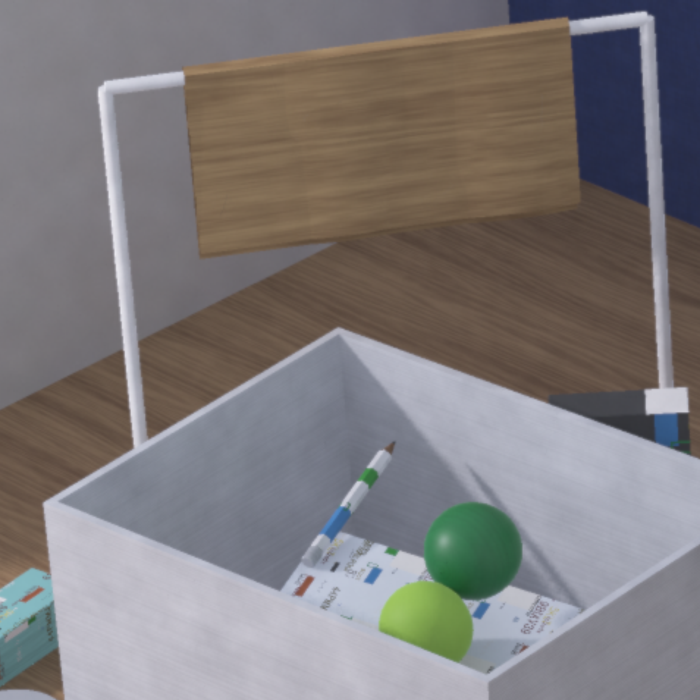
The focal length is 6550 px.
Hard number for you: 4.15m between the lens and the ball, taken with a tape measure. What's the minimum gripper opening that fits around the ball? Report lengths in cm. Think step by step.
Depth = 415.0 cm (from the question)
Edge pixels: (432, 523), (516, 576)
Size in the image = √((516 - 432)² + (576 - 523)²) = 99 px
True size = depth × size in the image / focal length = 415.0 × 99 / 6550 = 6.3 cm
